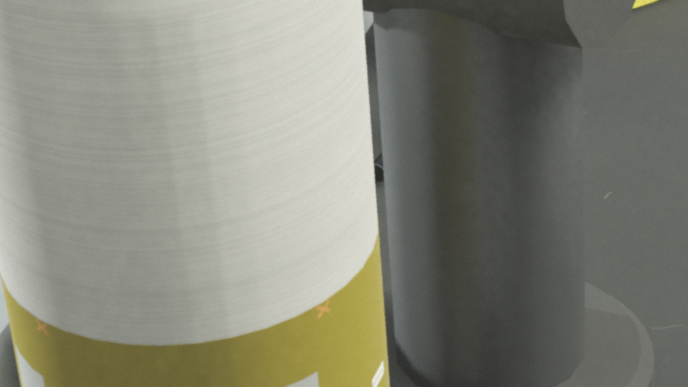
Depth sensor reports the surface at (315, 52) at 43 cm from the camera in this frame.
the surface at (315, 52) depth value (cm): 43
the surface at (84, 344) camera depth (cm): 45.4
